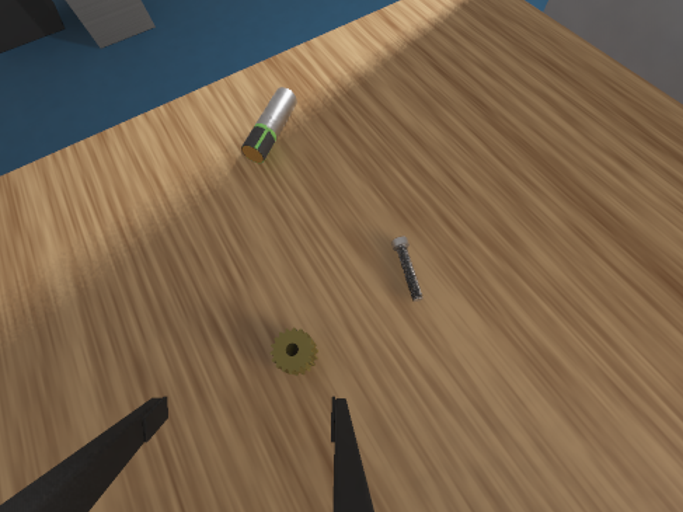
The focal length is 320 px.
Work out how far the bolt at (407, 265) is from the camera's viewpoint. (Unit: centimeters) 22.6 centimetres
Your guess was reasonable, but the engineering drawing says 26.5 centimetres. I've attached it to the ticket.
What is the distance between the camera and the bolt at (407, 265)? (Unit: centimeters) 26.5 centimetres
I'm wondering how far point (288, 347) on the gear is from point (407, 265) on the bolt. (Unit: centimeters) 11.4 centimetres
